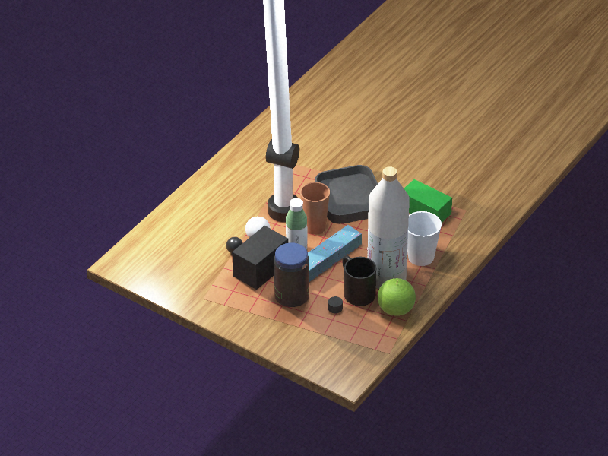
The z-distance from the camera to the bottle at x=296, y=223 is 4.38 m.
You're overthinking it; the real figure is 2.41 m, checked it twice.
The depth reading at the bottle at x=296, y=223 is 2.41 m.
